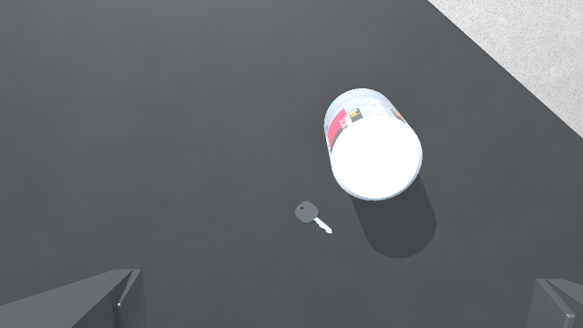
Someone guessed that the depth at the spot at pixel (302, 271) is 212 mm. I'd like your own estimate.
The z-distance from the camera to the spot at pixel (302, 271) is 538 mm.
